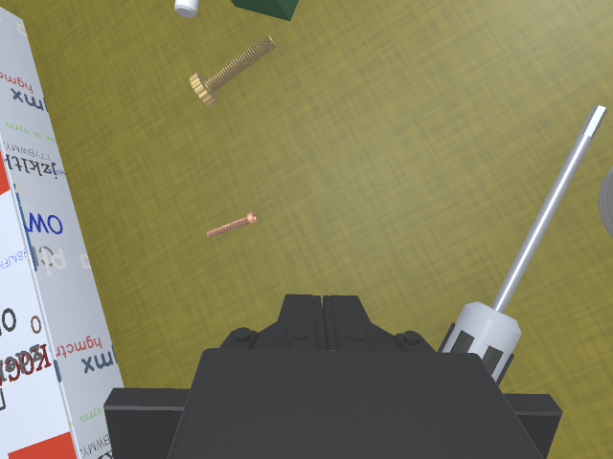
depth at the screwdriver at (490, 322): 123 millimetres
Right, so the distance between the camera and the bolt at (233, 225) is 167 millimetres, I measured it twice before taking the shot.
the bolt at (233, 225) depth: 167 millimetres
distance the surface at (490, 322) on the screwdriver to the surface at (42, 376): 161 millimetres
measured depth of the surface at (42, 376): 156 millimetres
